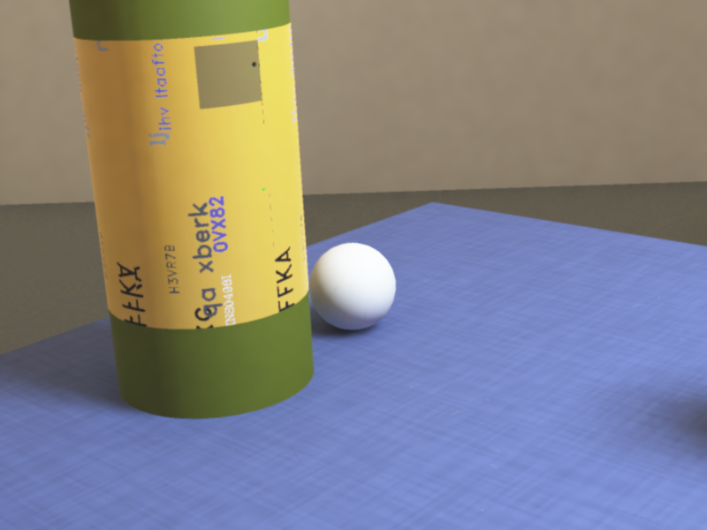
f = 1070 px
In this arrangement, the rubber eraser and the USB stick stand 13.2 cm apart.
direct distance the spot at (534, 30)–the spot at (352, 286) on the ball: 324.3 cm
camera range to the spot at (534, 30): 359.3 cm
